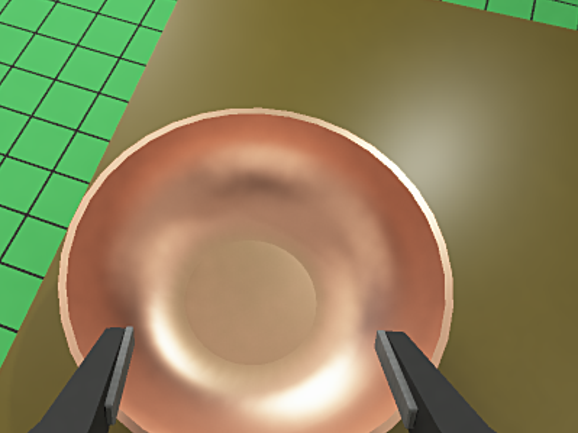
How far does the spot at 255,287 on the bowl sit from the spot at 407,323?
0.068 metres

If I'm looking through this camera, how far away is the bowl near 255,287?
0.249 metres

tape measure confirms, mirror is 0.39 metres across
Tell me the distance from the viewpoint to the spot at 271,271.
0.254 metres

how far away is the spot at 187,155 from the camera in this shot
0.25 metres

